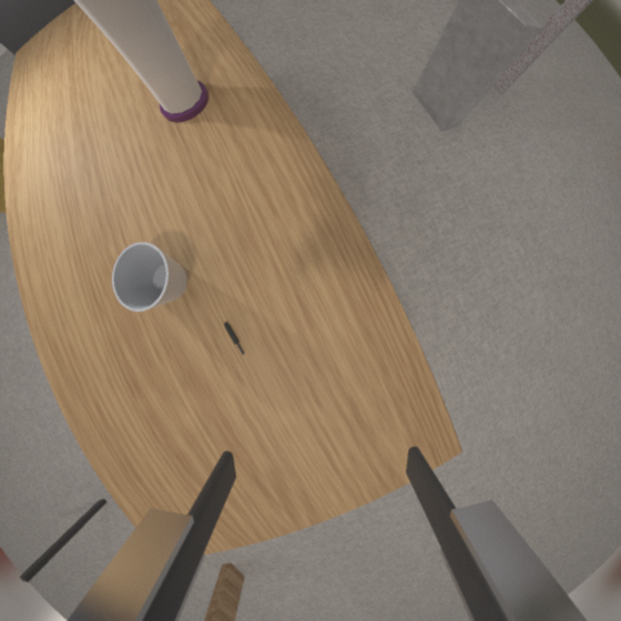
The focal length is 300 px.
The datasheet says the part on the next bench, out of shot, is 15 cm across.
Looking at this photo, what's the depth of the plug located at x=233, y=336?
41.8 cm
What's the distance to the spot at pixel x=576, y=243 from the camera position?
132.3 cm
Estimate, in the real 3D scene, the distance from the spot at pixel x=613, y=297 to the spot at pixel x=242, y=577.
307.4 cm
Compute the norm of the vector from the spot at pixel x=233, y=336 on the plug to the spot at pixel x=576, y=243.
202.8 cm
